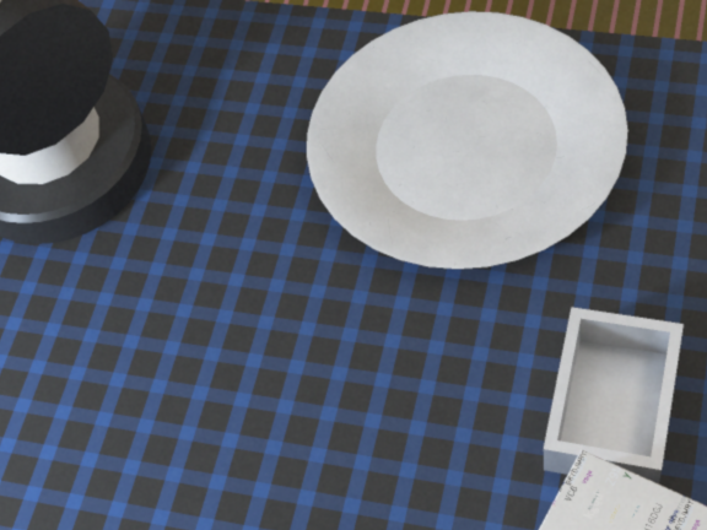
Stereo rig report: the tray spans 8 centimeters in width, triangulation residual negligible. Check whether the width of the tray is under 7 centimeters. nope
